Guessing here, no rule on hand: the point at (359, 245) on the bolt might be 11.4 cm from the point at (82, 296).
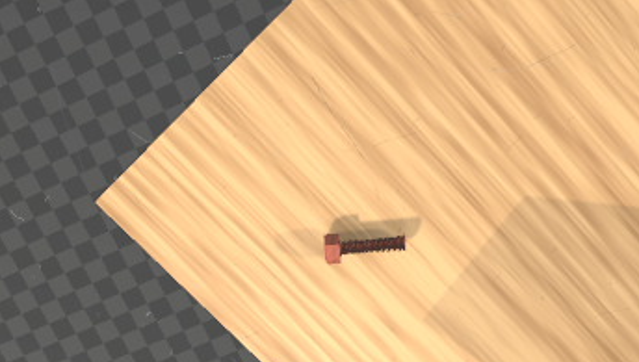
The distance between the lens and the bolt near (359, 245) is 35 cm.
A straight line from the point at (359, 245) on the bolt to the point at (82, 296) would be 13.7 cm long.
